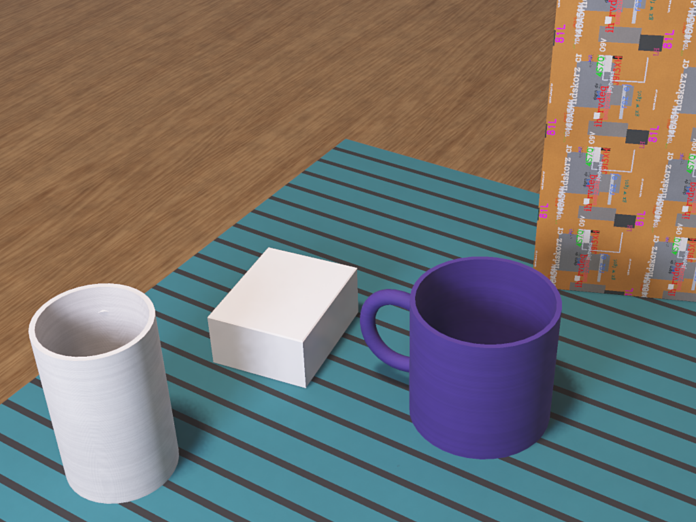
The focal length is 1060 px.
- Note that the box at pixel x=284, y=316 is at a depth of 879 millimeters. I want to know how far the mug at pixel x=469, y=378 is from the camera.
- It's 764 millimeters away.
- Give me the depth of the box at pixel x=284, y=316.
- I'll go with the given 879 millimeters.
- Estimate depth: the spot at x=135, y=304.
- Depth: 771 millimeters.
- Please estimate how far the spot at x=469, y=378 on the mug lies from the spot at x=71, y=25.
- I get 4076 millimeters.
